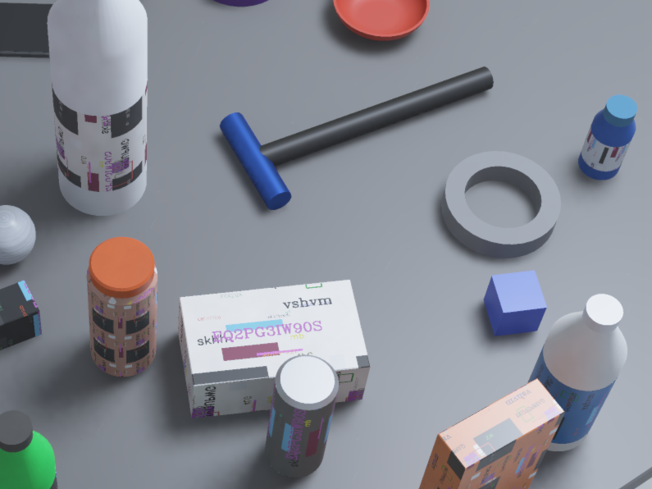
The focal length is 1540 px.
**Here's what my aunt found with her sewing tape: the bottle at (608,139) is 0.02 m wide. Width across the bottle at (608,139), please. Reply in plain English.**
The width of the bottle at (608,139) is 0.02 m.

